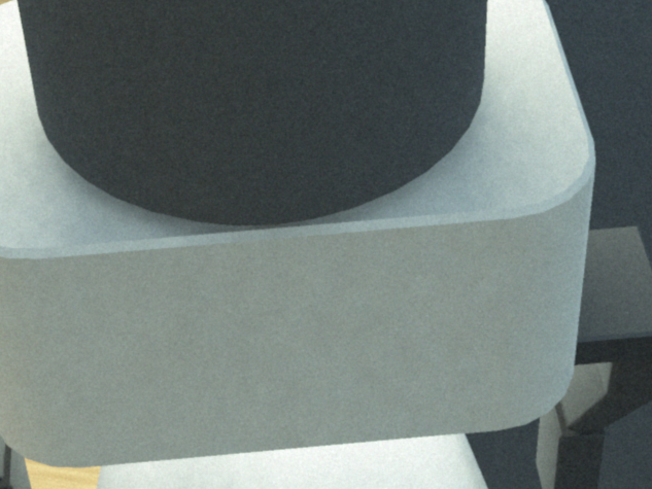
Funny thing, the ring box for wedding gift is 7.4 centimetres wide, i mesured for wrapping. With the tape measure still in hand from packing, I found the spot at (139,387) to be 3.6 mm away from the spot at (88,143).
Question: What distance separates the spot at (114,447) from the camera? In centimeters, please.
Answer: About 22.7 centimetres.

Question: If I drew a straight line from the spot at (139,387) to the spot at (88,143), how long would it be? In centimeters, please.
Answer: I think there's been a mix-up: it looks like 3.6 centimetres, not 3.6 mm.

